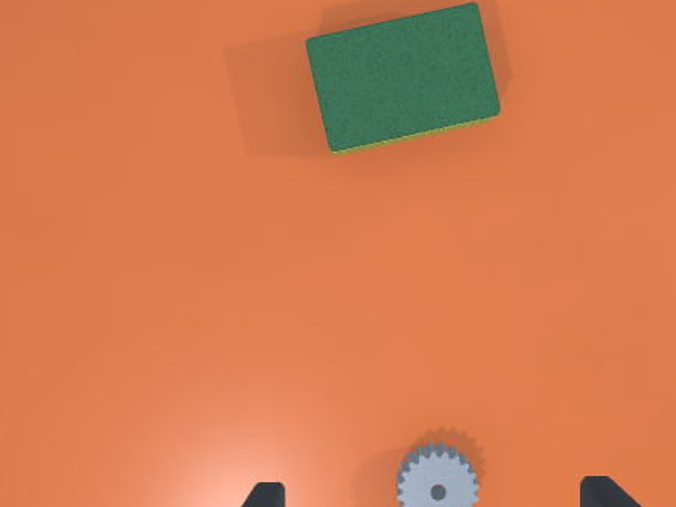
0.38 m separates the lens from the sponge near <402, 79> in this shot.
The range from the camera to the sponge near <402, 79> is 0.38 m.
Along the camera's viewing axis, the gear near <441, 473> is 0.4 m out.
